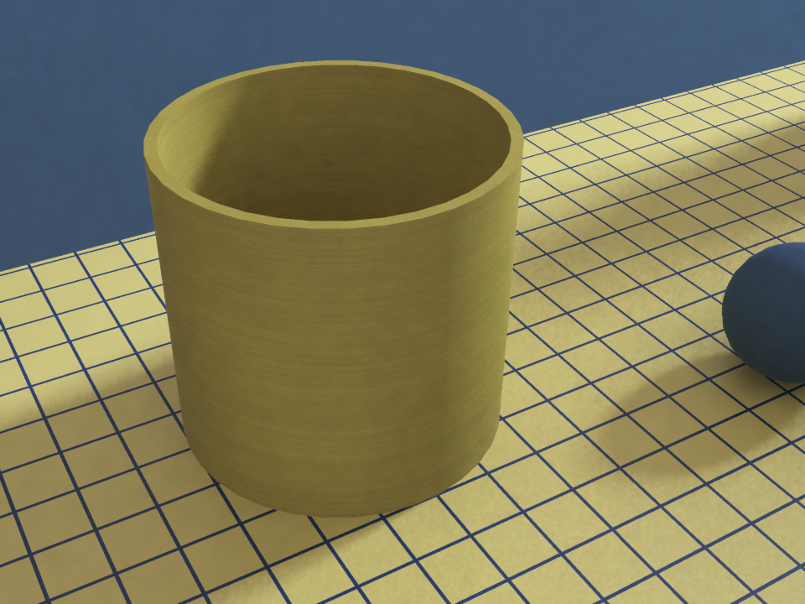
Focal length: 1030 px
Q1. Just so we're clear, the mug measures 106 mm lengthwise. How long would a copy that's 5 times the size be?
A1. 530 mm

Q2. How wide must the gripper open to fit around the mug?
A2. approximately 73 mm

